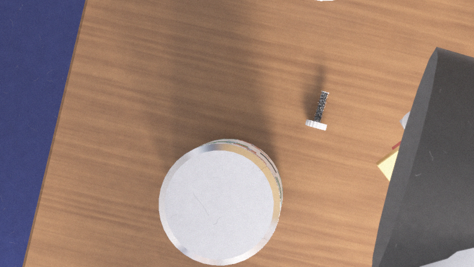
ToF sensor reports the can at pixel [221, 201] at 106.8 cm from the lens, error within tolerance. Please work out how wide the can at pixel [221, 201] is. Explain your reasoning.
Depth = 106.8 cm (given)
Edge pixels: (158, 202), (282, 202)
Size in the image = 282 − 158 = 124 px
Focal length ≈ 1480 px
True size = depth × size in the image ÷ focal length = 106.8 × 124 ÷ 1480 = 8.9 cm
